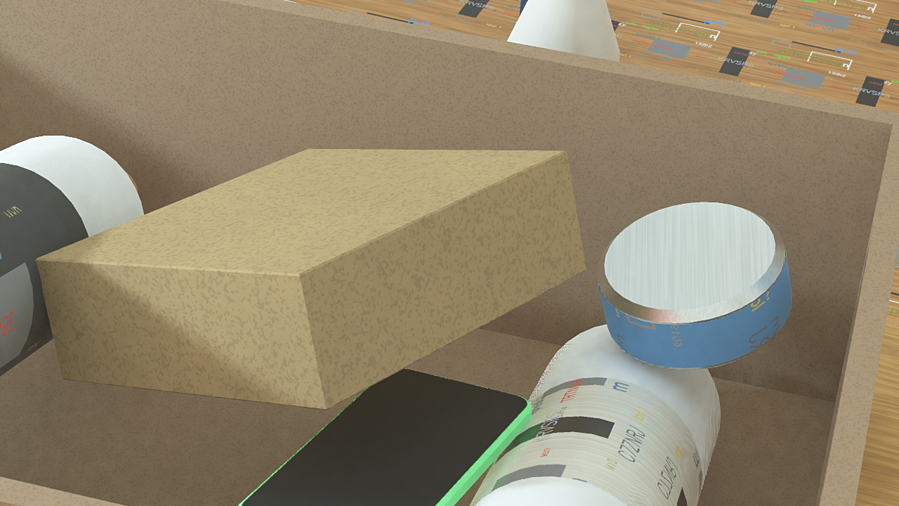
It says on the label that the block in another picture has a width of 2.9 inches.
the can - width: 3.3 inches
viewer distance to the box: 32.1 inches
